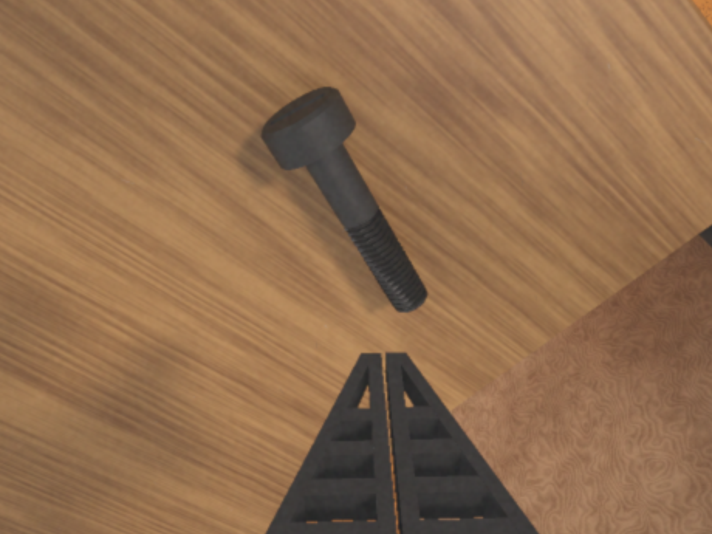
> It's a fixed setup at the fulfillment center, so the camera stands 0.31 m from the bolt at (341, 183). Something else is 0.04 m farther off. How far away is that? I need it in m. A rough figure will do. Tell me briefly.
Going by the figure you gave, it's 0.35 m.
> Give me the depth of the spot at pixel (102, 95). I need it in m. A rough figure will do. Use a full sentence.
The scene depth at the spot at pixel (102, 95) is 0.32 m.
